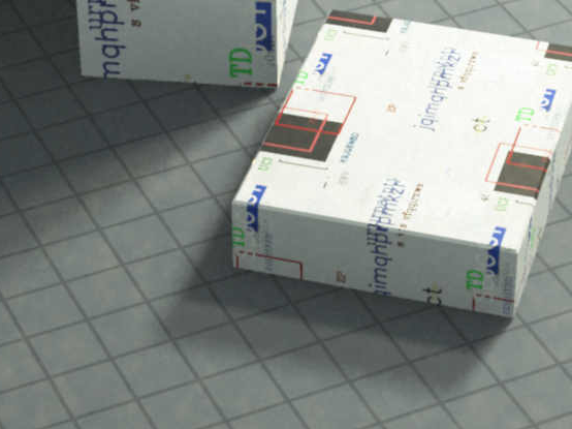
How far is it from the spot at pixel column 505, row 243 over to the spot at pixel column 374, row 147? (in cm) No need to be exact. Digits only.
5

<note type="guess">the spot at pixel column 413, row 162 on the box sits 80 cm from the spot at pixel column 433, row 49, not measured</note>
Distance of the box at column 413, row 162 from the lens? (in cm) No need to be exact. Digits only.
63

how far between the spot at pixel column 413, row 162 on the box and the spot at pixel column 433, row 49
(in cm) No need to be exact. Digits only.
5

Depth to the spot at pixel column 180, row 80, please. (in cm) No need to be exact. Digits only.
70

